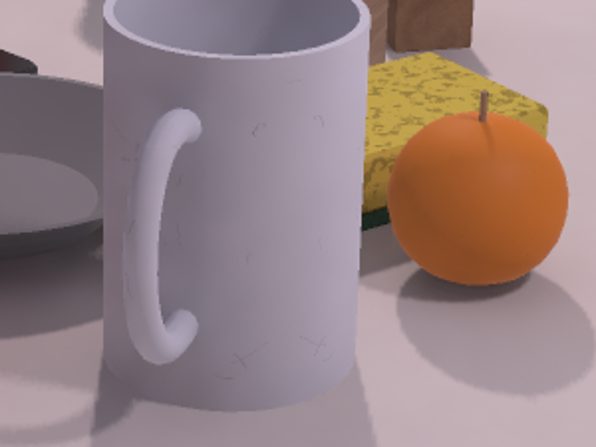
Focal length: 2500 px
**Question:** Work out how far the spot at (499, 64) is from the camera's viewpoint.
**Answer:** 1020mm.

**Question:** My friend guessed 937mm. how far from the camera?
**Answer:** 1020mm.

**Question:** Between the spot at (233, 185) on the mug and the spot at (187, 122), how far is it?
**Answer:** 26mm.

